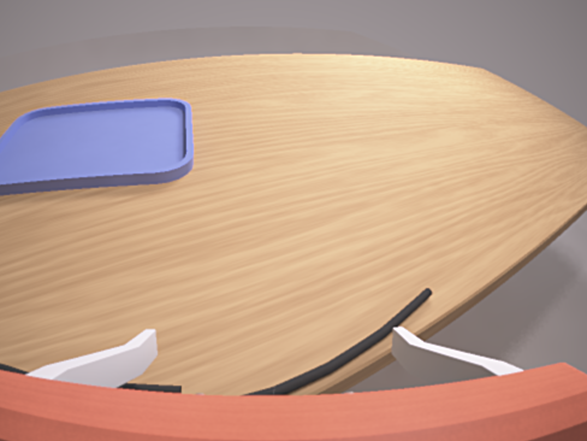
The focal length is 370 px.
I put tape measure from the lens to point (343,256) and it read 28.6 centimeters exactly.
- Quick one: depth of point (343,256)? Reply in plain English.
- Relative to the camera, point (343,256) sits at a depth of 28.6 centimeters.
